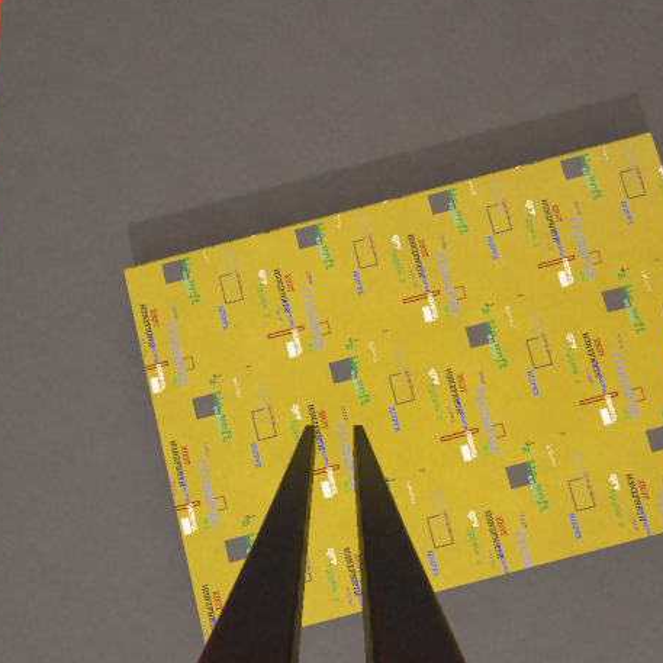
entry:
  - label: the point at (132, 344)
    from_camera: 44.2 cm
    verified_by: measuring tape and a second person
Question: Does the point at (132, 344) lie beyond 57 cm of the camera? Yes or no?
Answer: no

